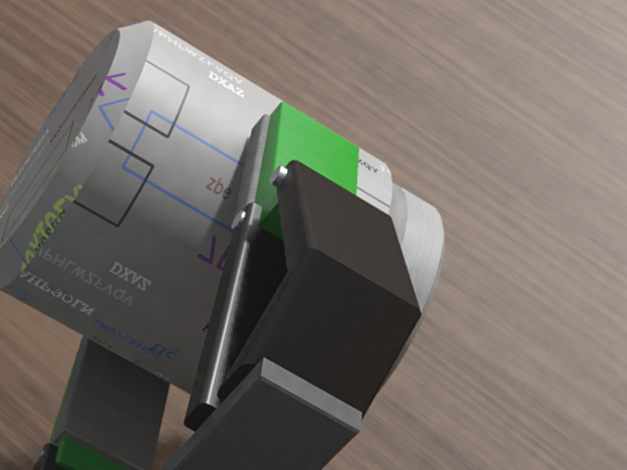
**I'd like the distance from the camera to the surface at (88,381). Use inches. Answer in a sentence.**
The surface at (88,381) sits about 17.4 in away.

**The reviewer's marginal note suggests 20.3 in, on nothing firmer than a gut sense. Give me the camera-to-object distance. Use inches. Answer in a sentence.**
That's 17.4 in.

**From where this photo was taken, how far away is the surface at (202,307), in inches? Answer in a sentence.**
It's roughly 16.3 in from the lens.

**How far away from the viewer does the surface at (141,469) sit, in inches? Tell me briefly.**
Approximately 17.1 in.

